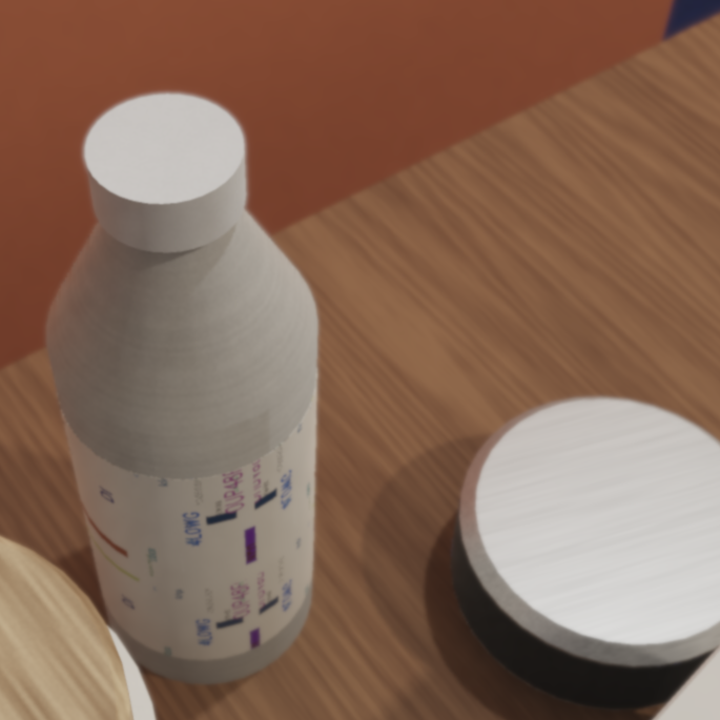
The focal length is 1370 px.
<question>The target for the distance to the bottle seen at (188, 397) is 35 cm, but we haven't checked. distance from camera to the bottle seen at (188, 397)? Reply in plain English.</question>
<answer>Close to 27.7 cm.</answer>
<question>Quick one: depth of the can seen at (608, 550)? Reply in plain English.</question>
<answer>36.4 cm, roughly.</answer>
